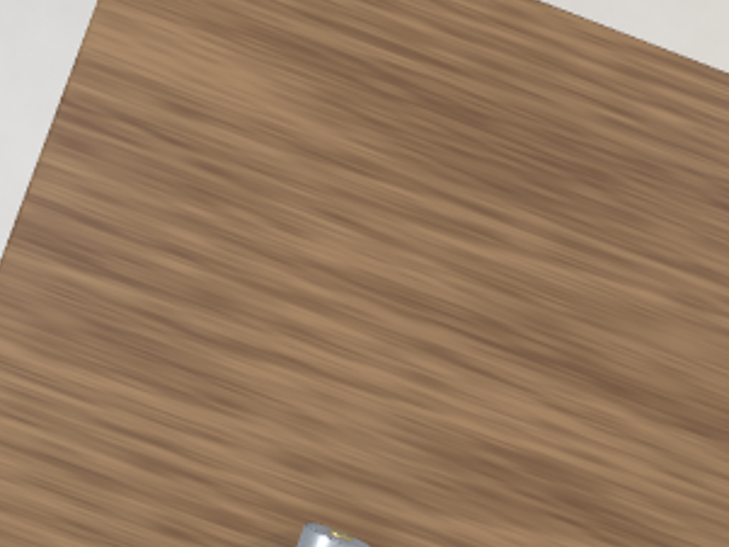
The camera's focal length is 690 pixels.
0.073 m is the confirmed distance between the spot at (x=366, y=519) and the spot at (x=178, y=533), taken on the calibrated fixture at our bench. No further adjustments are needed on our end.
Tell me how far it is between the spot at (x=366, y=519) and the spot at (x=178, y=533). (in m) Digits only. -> 0.073
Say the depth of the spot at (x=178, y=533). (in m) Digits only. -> 0.244
